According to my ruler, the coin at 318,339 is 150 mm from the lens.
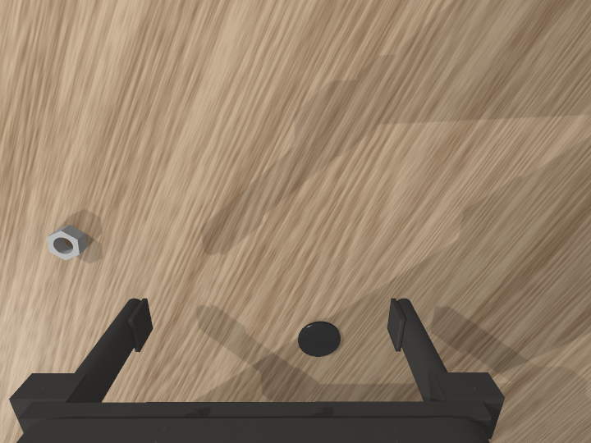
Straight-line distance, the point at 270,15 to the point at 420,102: 55 mm.
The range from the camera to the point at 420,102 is 114 mm.
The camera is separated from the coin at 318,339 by 150 mm.
